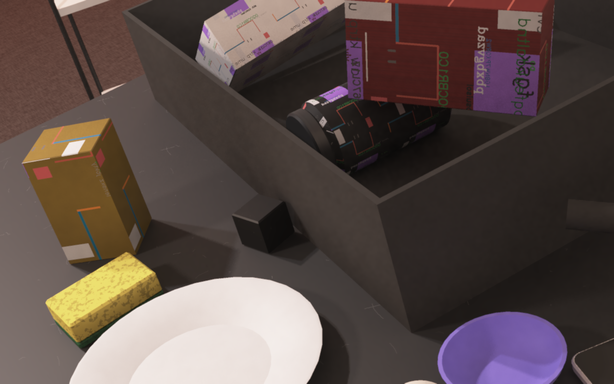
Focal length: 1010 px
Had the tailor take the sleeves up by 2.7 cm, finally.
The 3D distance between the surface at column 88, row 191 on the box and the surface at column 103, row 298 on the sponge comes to 11.4 cm.
